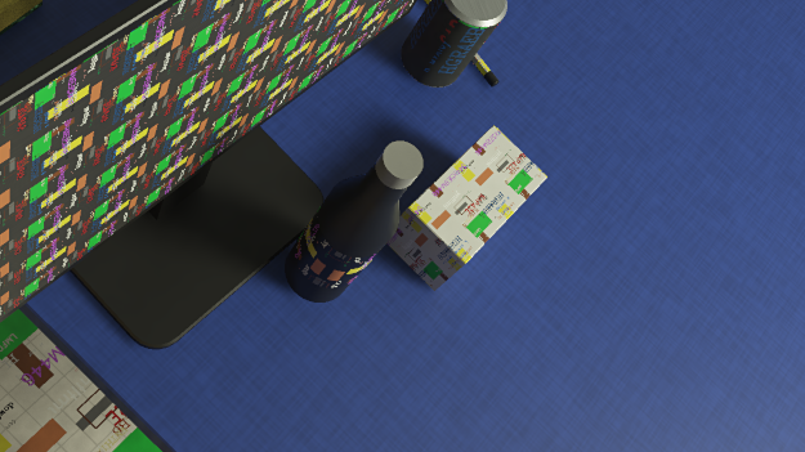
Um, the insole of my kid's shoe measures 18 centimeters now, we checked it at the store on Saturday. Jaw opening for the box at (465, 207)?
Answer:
around 7 centimeters
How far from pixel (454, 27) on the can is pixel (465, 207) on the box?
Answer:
around 17 centimeters
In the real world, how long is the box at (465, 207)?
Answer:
around 15 centimeters
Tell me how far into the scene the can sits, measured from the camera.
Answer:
around 95 centimeters
